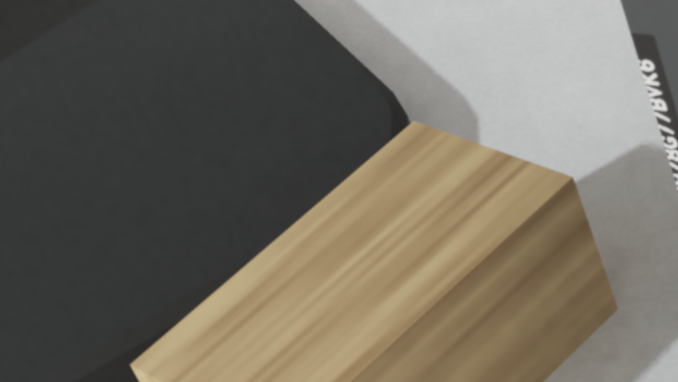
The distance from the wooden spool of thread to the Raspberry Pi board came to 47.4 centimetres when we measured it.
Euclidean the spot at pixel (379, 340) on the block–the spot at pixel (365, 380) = 0.6 centimetres.
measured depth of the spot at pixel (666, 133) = 21.4 centimetres.
